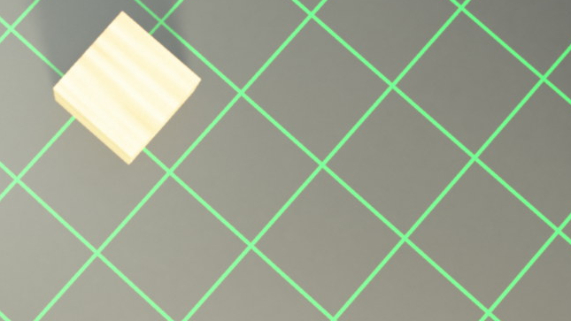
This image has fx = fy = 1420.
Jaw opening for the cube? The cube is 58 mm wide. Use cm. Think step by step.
Real size = 5.8 cm (given)
Answer: 5.8 cm
